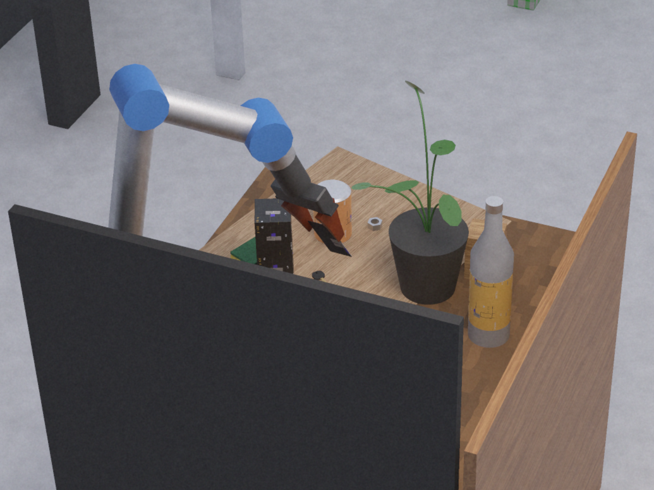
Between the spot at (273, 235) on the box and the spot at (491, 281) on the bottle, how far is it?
About 0.41 m.

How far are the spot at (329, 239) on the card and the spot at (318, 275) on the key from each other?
About 0.32 m.

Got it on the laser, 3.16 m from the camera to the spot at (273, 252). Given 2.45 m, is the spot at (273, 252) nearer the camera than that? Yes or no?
No.

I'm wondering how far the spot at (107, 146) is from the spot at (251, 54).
About 0.61 m.

